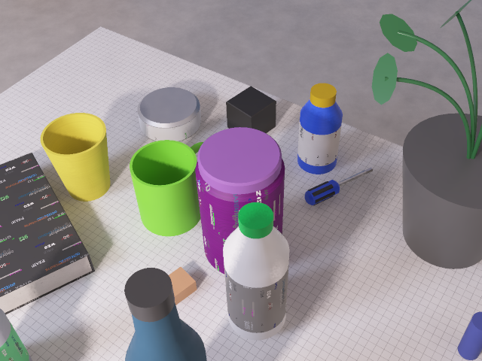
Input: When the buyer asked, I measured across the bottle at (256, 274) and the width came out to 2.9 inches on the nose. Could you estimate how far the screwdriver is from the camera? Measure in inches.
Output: The depth is 36.4 inches.
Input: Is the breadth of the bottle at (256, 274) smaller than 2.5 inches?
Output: Nope.
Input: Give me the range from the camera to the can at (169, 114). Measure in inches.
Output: 40.2 inches.
